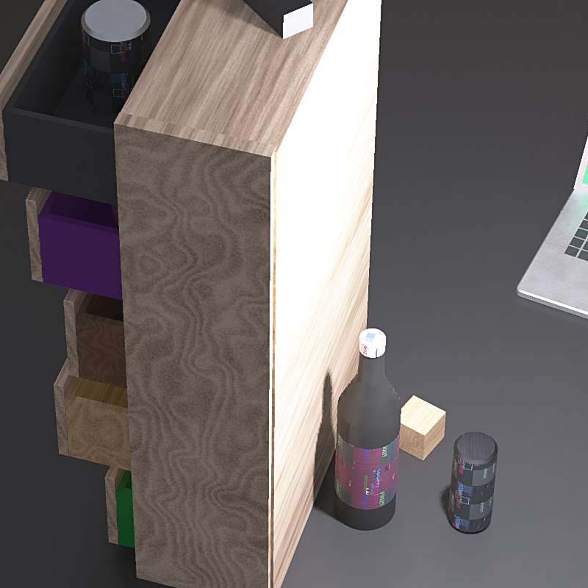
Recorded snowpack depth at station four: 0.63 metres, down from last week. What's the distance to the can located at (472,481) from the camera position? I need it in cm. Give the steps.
Real size ≈ 5.2 cm
Edge pixels: (451, 480), (494, 484)
Apparent size = √((494 - 451)² + (484 - 480)²) = 43 px
Focal length ≈ 2600 px
Distance = focal length · real size / apparent size = 2600 · 5.2 / 43 = 314.4 cm
